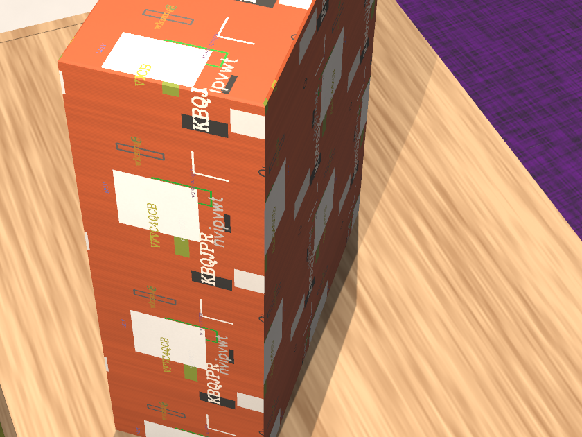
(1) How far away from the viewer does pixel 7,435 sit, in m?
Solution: 0.852
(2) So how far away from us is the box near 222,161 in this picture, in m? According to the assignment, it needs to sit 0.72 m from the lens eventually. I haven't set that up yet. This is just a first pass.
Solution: 0.384
